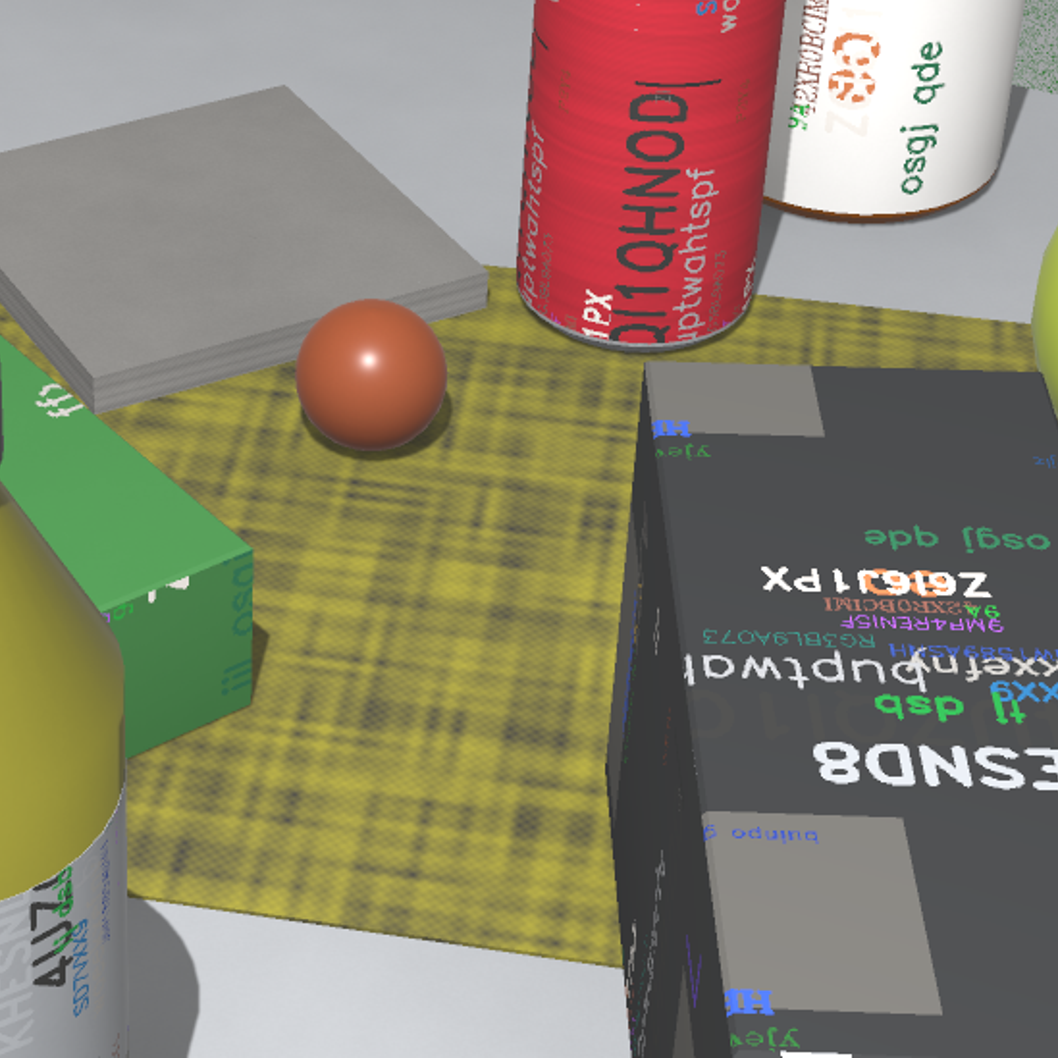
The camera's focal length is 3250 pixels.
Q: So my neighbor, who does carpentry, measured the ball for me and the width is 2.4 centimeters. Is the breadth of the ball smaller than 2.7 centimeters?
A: yes
